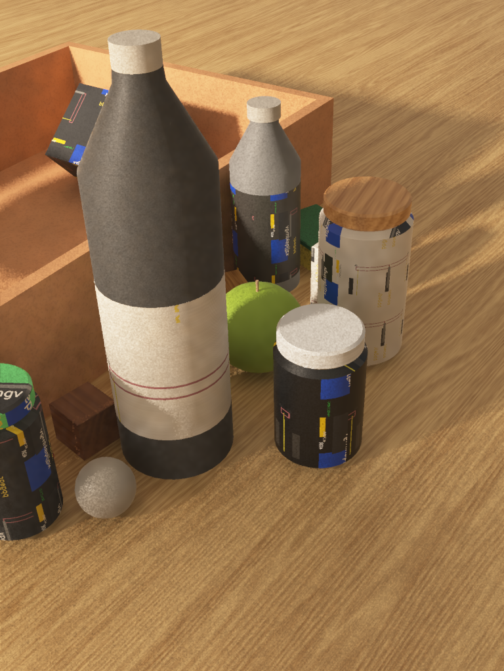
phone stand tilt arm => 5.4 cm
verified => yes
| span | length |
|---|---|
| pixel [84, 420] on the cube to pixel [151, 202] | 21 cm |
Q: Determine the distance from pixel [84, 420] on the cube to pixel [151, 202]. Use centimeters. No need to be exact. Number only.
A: 21
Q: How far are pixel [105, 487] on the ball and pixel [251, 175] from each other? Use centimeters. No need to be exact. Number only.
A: 32
